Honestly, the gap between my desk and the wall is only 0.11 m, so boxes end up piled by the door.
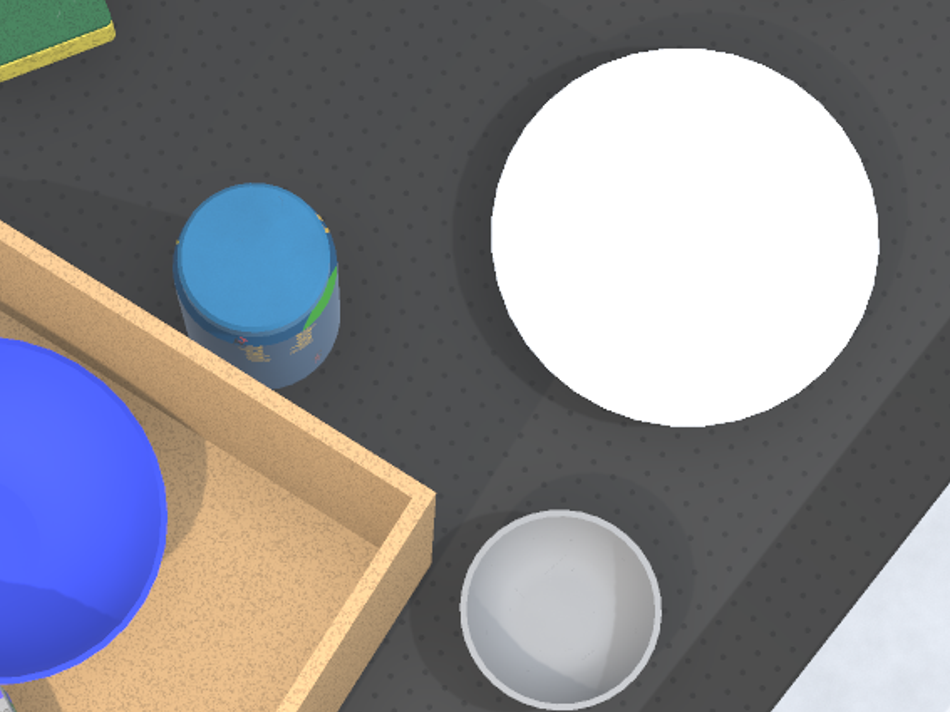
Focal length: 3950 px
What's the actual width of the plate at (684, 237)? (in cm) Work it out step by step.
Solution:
Depth ≈ 187.9 cm
Edges: (493, 237), (877, 237)
Span in pixels = 877 - 493 = 384 px
Physical span = depth × span in pixels / focal length = 187.9 × 384 / 3950 = 18.3 cm
